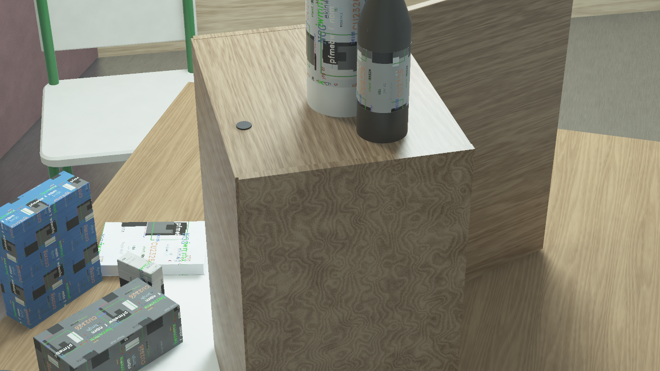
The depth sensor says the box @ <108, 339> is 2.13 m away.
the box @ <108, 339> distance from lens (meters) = 2.13
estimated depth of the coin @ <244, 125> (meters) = 1.65
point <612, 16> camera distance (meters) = 5.58
